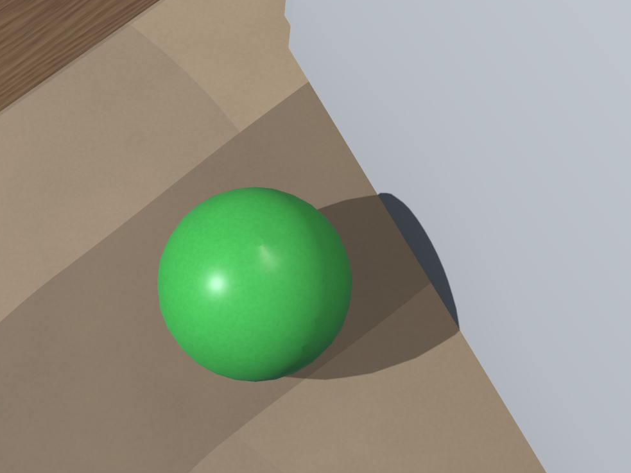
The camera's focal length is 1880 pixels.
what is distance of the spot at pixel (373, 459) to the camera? 42.2cm
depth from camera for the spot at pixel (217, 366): 40.6cm
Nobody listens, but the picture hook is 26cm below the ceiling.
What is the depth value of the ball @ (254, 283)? 39.4cm
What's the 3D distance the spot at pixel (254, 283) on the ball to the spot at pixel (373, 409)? 5.1cm
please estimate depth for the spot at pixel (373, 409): 42.7cm
